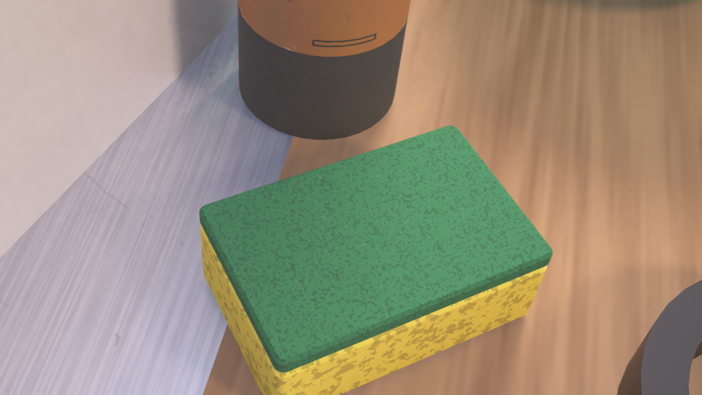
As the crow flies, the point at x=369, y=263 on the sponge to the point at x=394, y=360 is 0.031 m.
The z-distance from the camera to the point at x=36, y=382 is 0.261 m.
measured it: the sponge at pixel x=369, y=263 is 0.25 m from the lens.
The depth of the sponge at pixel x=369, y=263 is 0.25 m.
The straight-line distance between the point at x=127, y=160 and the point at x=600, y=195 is 0.165 m.
